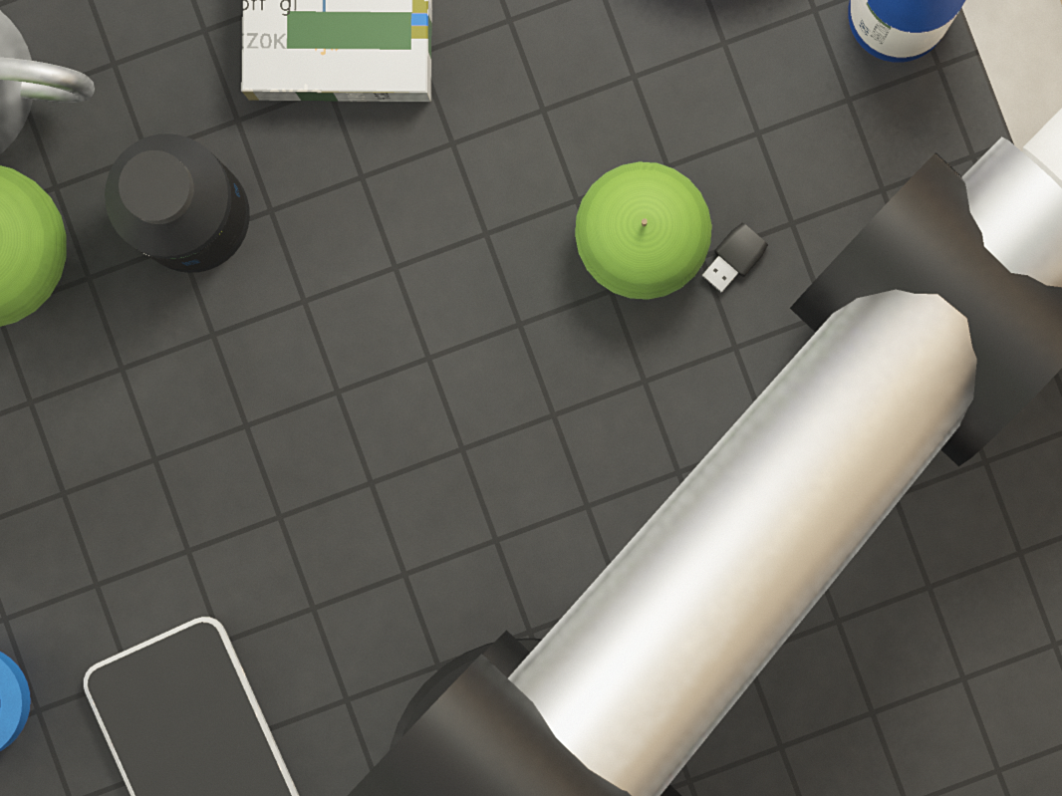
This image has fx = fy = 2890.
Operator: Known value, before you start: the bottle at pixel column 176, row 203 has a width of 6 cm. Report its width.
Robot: 6 cm.
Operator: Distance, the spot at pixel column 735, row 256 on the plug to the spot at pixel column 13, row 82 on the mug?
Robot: 38 cm.
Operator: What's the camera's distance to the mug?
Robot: 148 cm.
